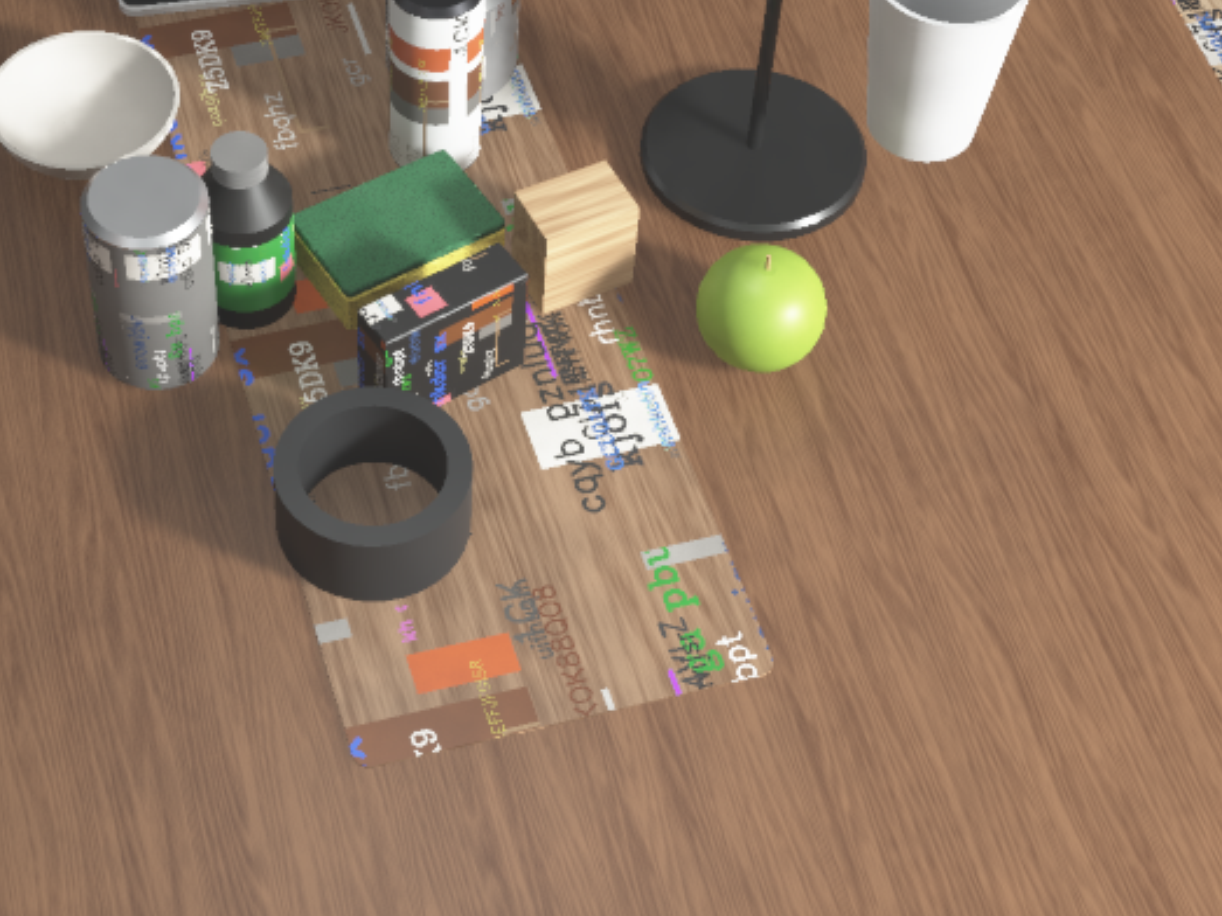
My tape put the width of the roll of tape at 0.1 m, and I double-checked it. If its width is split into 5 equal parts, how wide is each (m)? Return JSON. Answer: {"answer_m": 0.02}
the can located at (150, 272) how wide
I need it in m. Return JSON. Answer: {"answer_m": 0.07}
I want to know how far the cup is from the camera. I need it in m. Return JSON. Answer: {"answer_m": 1.4}
